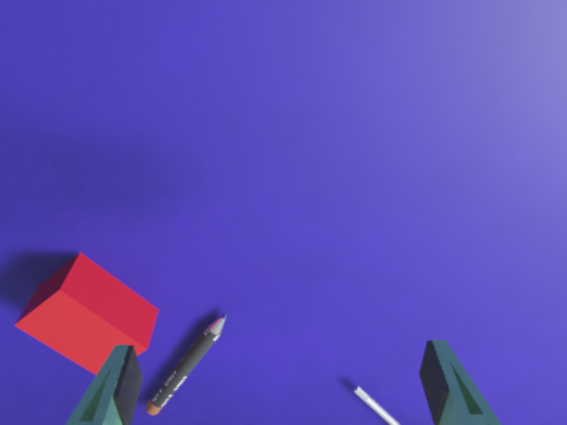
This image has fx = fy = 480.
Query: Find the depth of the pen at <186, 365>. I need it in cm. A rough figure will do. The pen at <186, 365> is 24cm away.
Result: 24cm.
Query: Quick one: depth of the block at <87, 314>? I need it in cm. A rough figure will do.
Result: 20cm.
